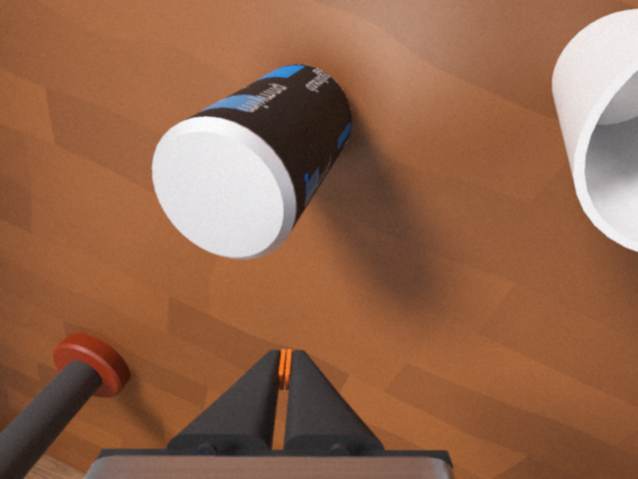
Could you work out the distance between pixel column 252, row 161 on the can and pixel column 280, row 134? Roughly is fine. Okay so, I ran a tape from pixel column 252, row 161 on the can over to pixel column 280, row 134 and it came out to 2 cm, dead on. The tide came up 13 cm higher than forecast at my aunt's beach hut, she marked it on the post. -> Between pixel column 252, row 161 on the can and pixel column 280, row 134, the distance is 2 cm.
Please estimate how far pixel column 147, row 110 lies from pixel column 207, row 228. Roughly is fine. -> The segment joining pixel column 147, row 110 and pixel column 207, row 228 has a length of 17 cm.
